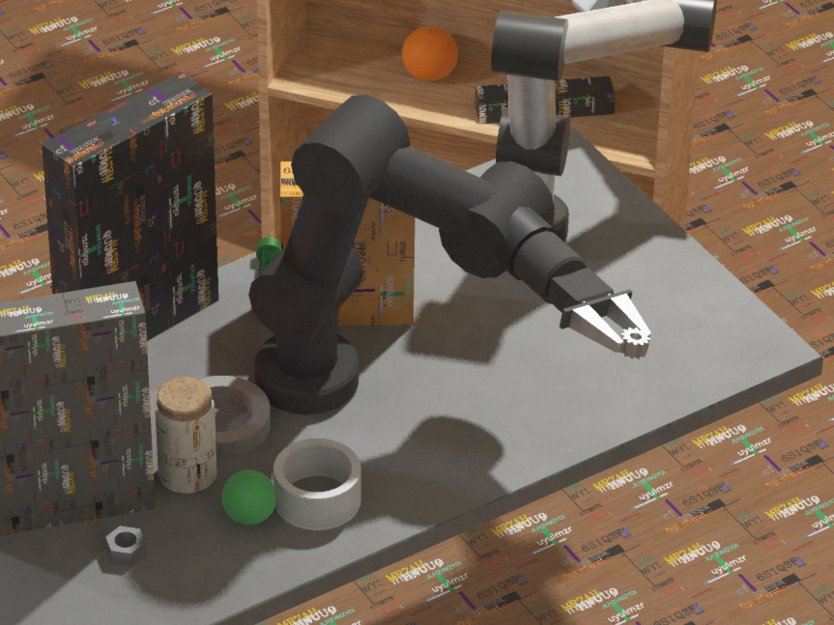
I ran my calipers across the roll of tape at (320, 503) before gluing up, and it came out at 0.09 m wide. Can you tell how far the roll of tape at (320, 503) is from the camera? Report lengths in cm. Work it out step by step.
Real span ≈ 9.0 cm, as given
Edges: (273, 484), (360, 484)
Span in pixels = 360 − 273 = 87 px
Focal length ≈ 3520 px
Depth = focal length × real span / span in pixels = 3520 × 9.0 / 87 = 364.1 cm
